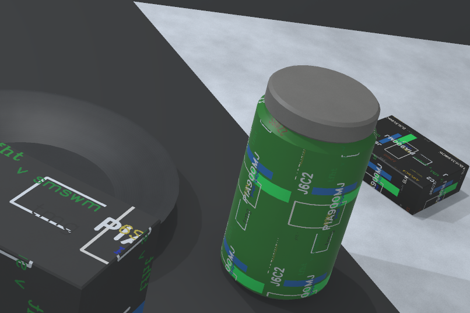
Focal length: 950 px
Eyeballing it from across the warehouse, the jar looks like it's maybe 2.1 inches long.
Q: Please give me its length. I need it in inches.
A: Approx. 6.2 inches
